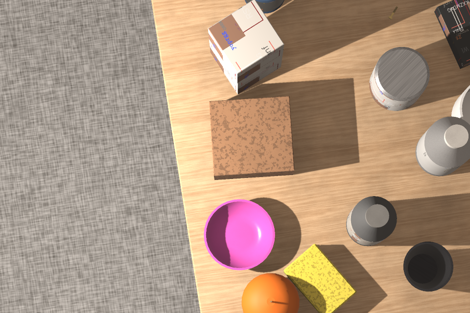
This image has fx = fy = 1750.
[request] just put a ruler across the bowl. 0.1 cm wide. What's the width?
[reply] About 0.1 m, going by the photo. Is 0.1 cm a typo?
